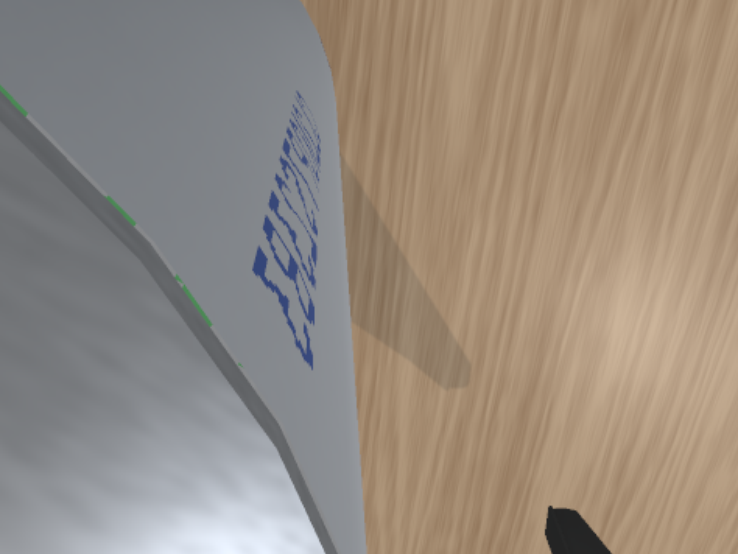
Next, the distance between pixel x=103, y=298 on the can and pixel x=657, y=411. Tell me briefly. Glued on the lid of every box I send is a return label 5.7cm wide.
Looks like 16.7cm.
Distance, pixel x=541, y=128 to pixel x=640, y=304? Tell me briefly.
Looks like 4.5cm.
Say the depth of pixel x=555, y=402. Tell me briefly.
It's 16cm away.
